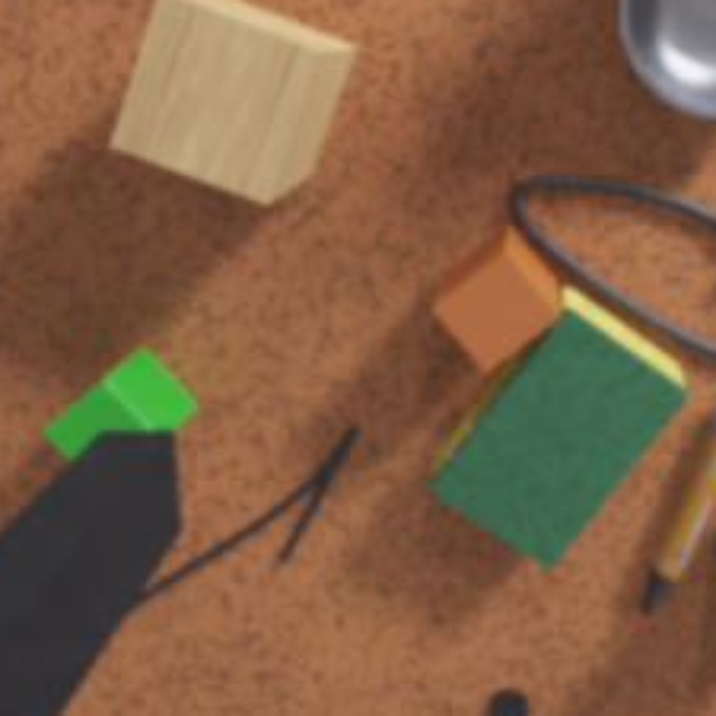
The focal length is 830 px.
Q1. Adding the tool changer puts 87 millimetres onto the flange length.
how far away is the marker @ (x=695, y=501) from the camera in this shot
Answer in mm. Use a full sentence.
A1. The marker @ (x=695, y=501) sits 355 millimetres from the camera.

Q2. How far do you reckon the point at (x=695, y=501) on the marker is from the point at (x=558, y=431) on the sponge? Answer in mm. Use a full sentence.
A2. The Euclidean distance from the point at (x=695, y=501) on the marker to the point at (x=558, y=431) on the sponge measures 73 millimetres.

